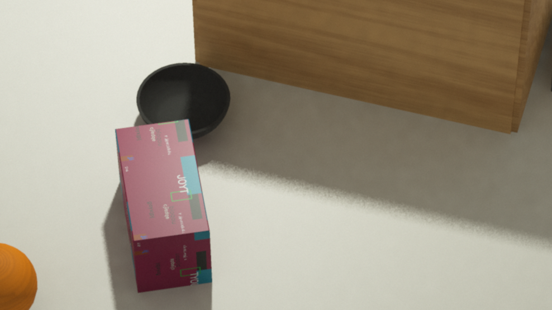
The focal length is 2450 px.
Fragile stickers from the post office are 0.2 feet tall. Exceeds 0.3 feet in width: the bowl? nope
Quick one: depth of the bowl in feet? 7.6
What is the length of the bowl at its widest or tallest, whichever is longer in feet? 0.3
